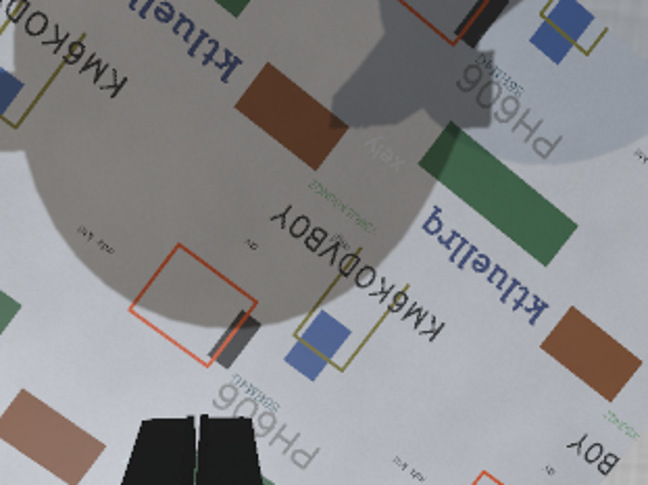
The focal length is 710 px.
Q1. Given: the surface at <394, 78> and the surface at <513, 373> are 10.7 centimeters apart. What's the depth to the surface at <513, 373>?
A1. About 25 centimeters

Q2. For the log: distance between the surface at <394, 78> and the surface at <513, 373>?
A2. 10.7 centimeters

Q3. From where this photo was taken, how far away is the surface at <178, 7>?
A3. About 21.9 centimeters

